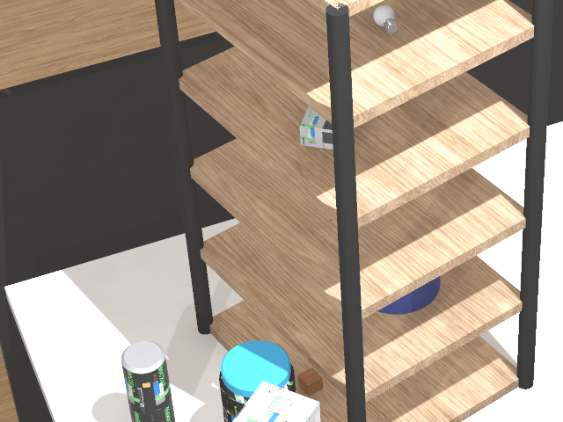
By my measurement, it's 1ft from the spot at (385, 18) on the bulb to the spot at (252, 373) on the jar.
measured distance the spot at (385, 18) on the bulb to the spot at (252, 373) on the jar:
1ft
